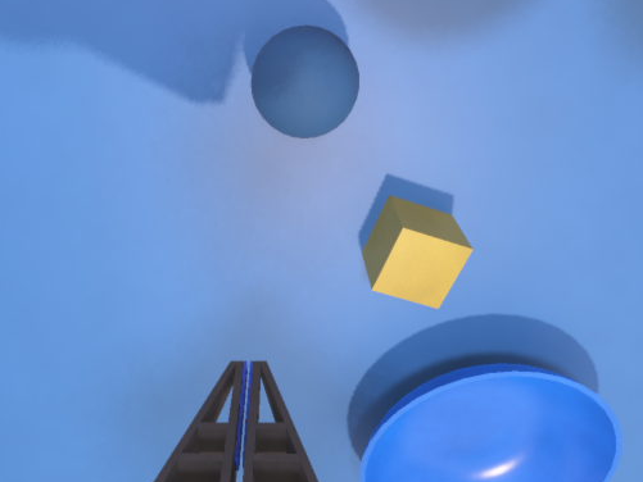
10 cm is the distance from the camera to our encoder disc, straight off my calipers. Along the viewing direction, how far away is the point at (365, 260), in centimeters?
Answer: 27 cm
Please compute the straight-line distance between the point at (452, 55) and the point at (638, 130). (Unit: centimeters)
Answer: 9 cm
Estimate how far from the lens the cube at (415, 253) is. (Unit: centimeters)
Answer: 24 cm
